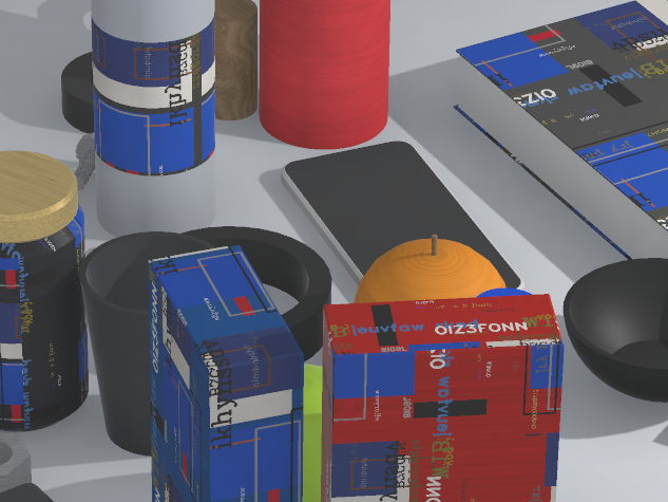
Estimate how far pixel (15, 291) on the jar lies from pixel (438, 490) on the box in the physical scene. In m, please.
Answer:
Estimated: 0.27m.
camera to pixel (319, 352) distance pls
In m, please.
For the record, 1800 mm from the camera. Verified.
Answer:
Depth: 1.8m.
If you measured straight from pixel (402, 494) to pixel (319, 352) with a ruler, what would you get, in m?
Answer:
Straight line: 0.29m.
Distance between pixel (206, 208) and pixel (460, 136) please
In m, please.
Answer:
I get 0.16m.
